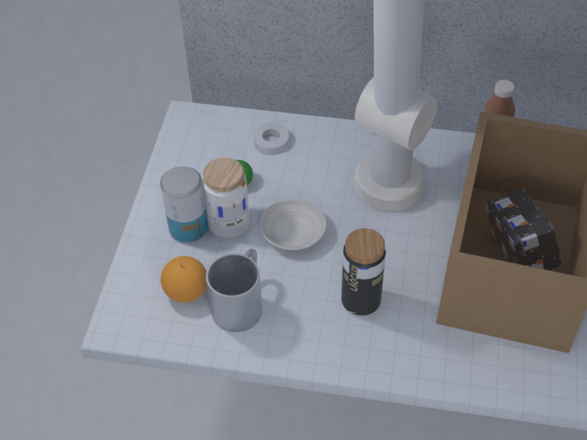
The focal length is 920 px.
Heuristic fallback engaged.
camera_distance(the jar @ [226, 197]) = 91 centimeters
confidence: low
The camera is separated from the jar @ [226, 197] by 144 centimeters.
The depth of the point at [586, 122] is 181 centimeters.
